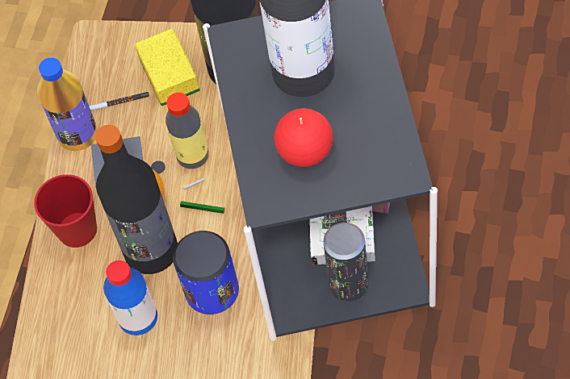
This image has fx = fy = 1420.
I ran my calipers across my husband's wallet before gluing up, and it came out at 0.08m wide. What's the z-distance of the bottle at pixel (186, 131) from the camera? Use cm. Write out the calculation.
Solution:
Physical span ≈ 4.4 cm
Endpoints: (170, 135), (201, 126)
Span in the image = √((201 − 170)² + (135 − 126)²) = 32 px
Depth = focal length × physical span ÷ span in the image = 1420 × 4.4 ÷ 32 = 195.3 cm
